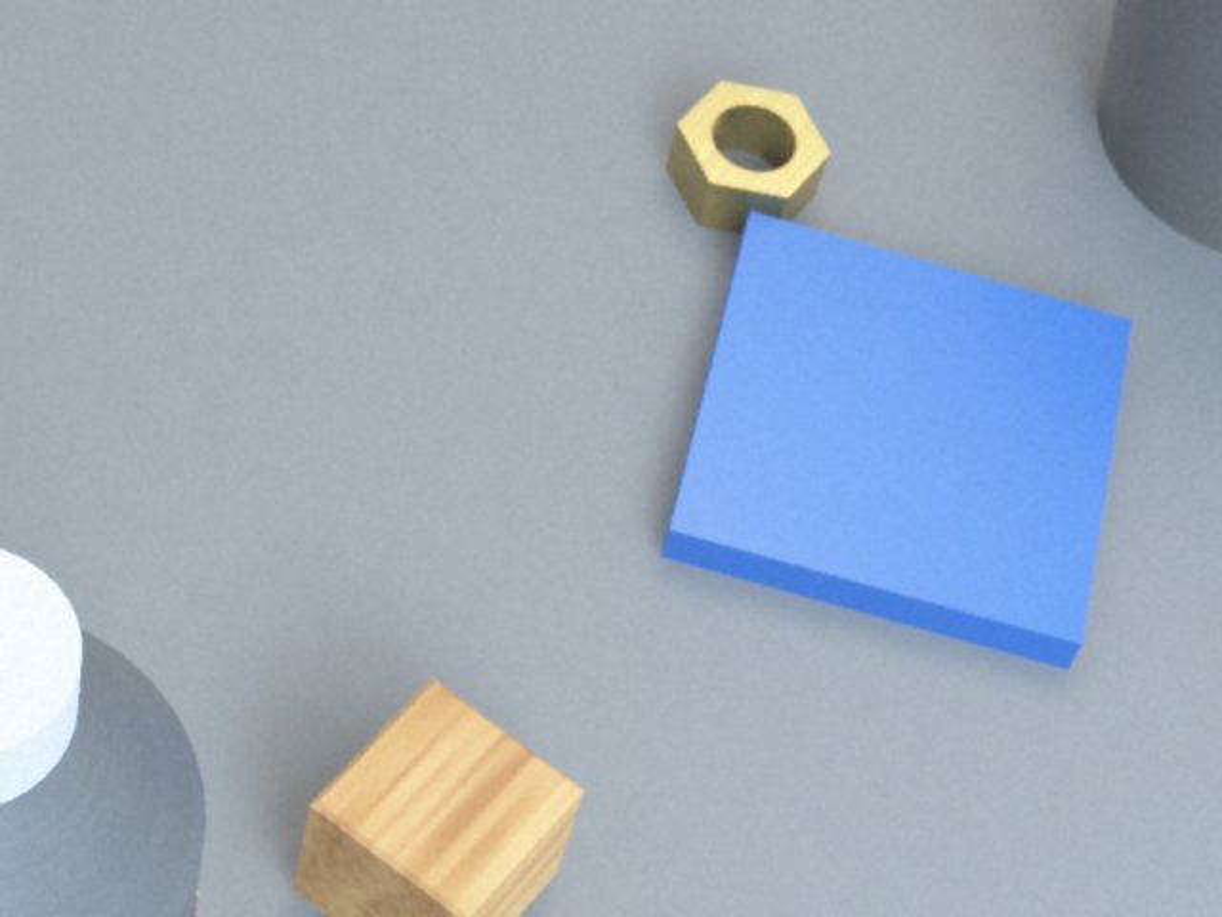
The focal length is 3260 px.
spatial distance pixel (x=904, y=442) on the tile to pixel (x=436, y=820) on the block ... 0.13 metres
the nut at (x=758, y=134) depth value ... 0.63 metres
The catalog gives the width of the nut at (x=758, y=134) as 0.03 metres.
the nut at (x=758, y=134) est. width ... 0.03 metres
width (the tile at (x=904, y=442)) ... 0.08 metres
